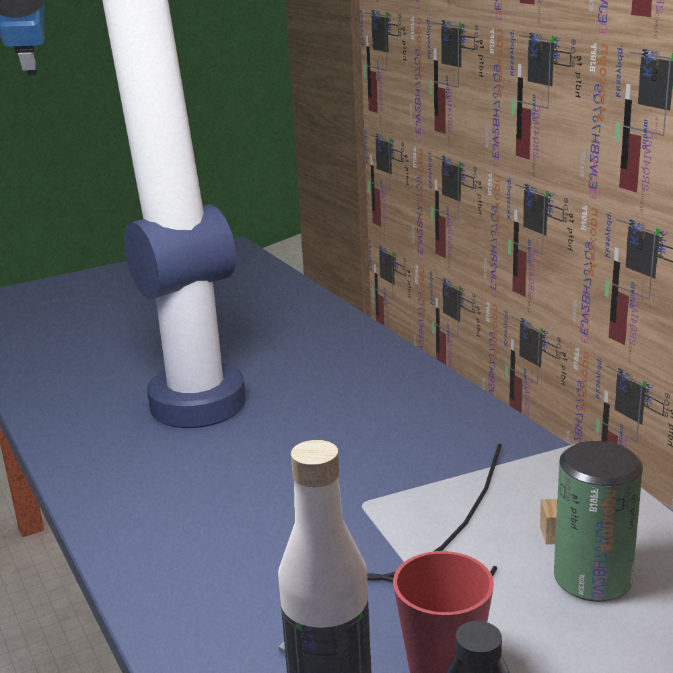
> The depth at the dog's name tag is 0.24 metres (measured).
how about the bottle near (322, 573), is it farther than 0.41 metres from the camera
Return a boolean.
True
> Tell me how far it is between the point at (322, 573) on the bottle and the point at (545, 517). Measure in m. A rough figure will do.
0.33 metres.
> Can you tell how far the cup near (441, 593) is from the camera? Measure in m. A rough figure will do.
0.77 metres.
